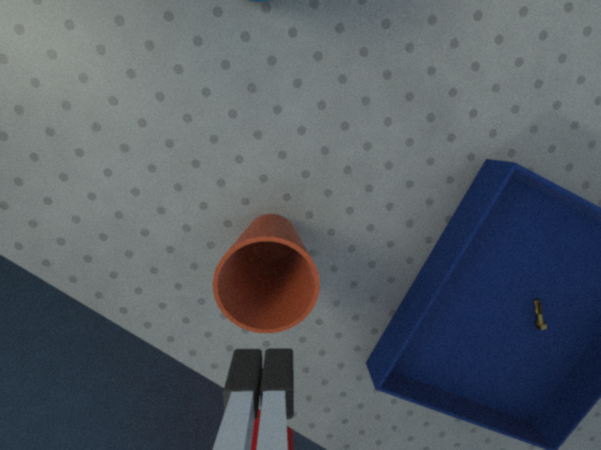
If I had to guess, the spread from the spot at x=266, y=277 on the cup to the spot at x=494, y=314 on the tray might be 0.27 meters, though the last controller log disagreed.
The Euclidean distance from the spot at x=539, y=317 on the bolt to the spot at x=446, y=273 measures 0.14 meters.
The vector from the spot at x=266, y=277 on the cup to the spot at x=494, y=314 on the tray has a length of 0.24 meters.
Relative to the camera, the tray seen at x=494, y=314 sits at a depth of 0.33 meters.
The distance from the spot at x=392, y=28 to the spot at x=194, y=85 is 0.17 meters.
